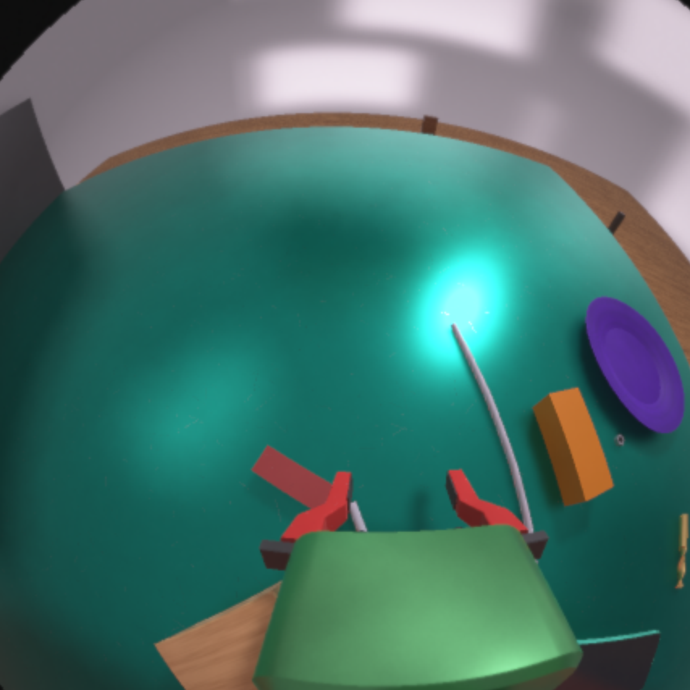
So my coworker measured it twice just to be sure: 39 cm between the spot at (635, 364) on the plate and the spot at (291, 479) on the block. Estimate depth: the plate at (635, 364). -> 23.8 cm
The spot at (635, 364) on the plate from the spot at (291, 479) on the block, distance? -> 39 cm
